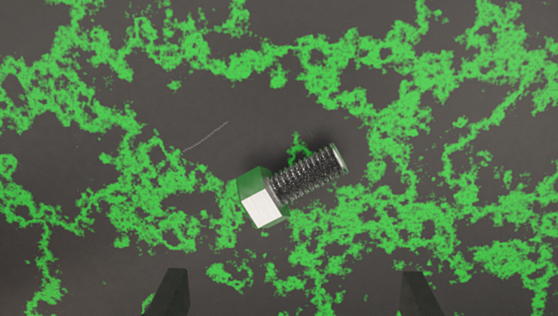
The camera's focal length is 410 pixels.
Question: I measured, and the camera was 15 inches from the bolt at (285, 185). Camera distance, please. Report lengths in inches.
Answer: 15 inches.

